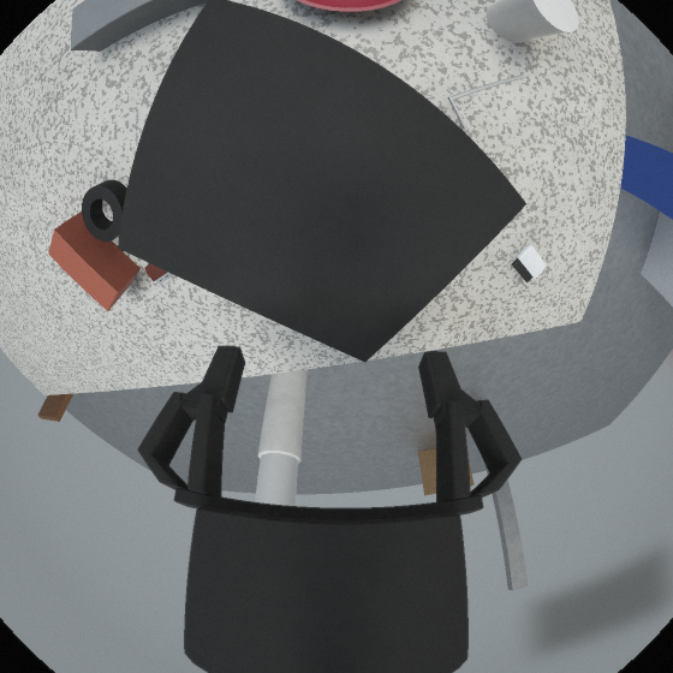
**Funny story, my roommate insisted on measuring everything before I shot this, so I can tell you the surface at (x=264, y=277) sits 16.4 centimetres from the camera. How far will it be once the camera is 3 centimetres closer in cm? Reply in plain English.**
That comes to 13.4 centimetres.

